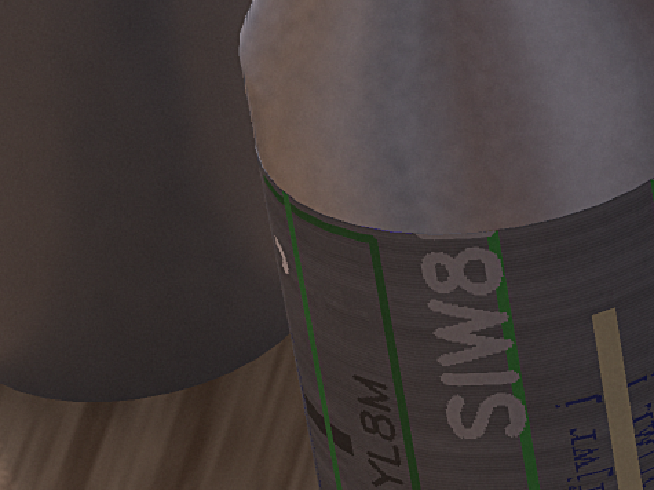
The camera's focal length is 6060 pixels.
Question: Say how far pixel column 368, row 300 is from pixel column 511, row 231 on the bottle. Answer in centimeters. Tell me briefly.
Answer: 2 centimetres or so.

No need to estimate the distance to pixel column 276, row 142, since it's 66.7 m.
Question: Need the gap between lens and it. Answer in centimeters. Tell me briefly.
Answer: That 66.7 m doesn't fit this picture. I'd estimate 66.7 centimetres.

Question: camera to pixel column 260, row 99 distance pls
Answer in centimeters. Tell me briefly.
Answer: That's 66.6 centimetres.

